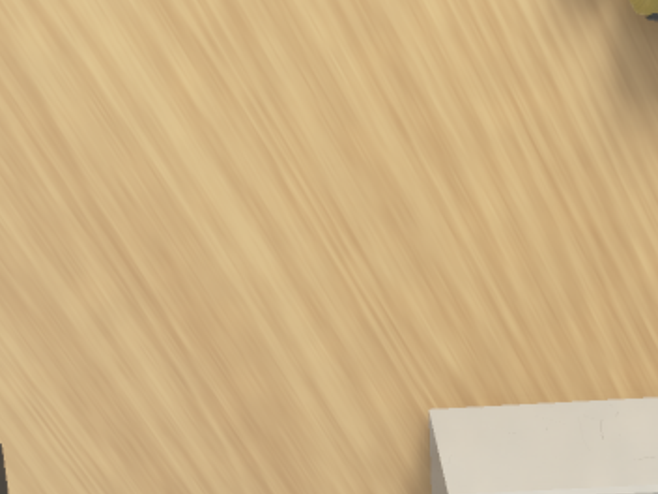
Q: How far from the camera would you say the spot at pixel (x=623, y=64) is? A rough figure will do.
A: 8 inches.
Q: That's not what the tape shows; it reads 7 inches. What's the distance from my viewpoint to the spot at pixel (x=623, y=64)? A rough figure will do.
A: 7 inches.
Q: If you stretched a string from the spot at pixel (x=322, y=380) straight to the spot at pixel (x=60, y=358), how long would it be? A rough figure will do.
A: 2 inches.
